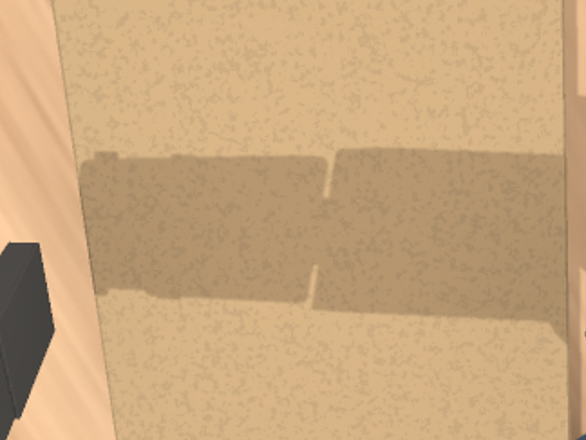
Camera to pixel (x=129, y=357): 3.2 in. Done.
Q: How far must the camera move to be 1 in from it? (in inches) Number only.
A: 2.2
